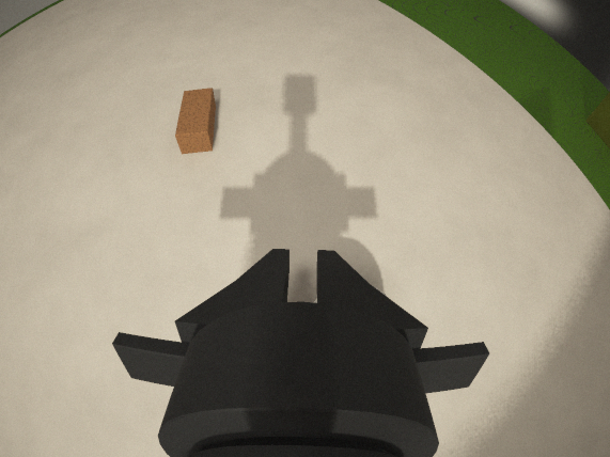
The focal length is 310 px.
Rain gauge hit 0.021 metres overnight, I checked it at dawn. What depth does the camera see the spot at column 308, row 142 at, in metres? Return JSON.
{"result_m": 0.27}

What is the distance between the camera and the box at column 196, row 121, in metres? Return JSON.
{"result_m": 0.24}

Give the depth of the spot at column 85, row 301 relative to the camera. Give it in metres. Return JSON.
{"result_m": 0.189}

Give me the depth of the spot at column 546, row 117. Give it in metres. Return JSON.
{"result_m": 1.521}

